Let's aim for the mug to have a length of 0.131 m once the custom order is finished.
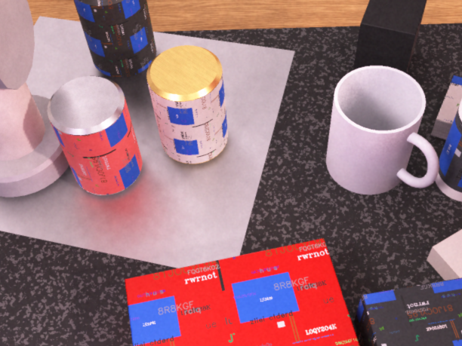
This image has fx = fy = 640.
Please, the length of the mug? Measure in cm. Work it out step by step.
Depth ≈ 63.3 cm
Opposite edges: (369, 66), (386, 190)
Size in the image = √((386 − 369)² + (190 − 66)²) = 125 px
True size = depth × size in the image ÷ focal length = 63.3 × 125 ÷ 640 = 12.4 cm
